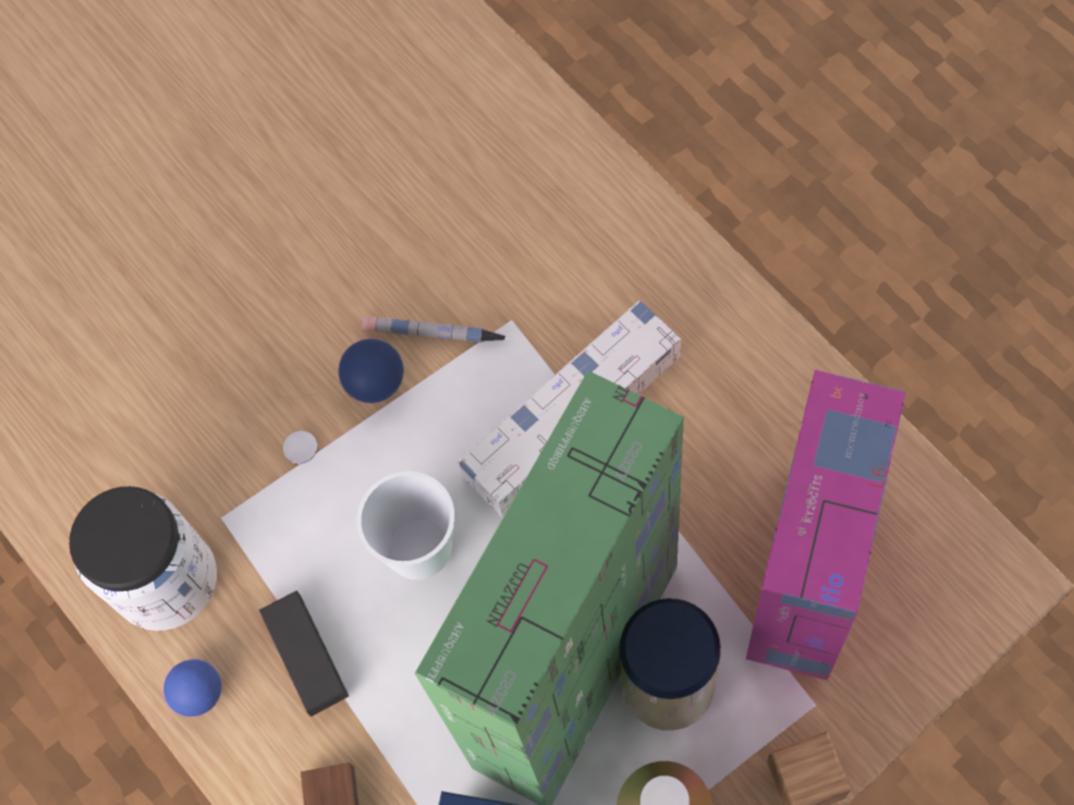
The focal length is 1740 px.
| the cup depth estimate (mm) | 1285 |
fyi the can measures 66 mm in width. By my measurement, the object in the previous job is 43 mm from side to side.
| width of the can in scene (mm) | 66 |
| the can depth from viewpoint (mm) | 1188 |
